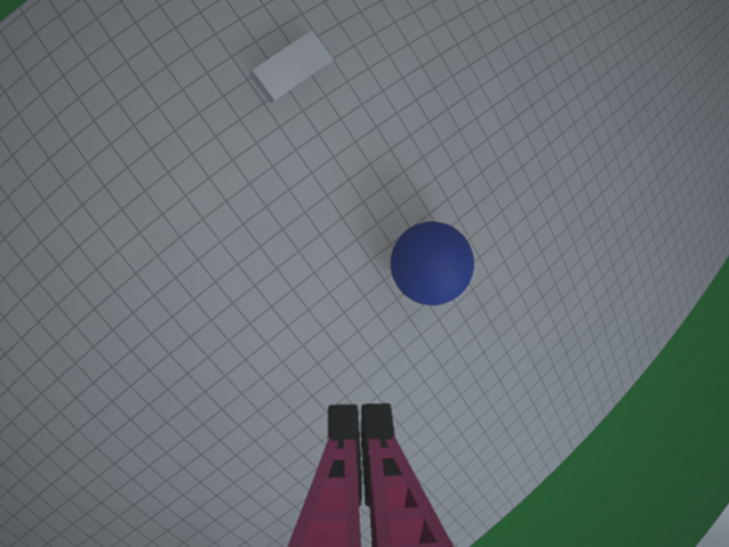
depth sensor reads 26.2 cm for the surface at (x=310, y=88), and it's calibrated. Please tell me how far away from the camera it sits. 26.2 cm
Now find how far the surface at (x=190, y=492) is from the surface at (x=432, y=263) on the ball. about 22.4 cm
